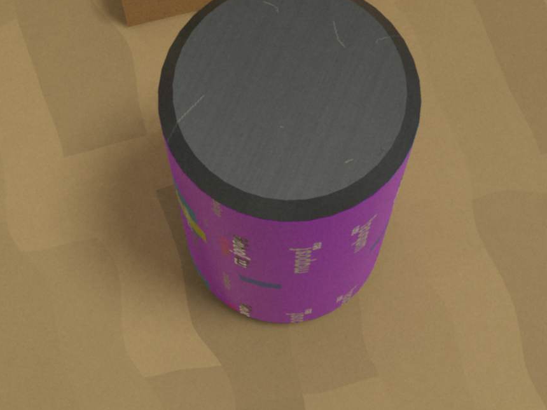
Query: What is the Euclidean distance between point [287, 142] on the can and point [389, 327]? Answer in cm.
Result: 12.9 cm
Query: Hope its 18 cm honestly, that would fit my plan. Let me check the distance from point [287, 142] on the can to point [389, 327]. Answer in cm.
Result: 12.9 cm
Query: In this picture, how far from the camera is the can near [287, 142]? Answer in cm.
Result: 29.5 cm
